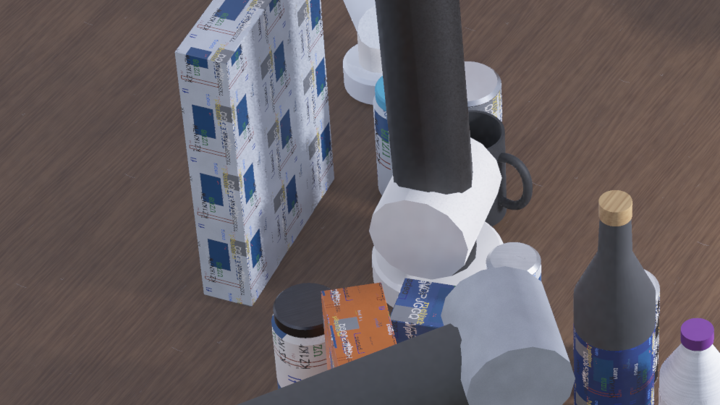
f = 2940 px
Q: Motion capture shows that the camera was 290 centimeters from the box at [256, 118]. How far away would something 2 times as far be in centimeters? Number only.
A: 580
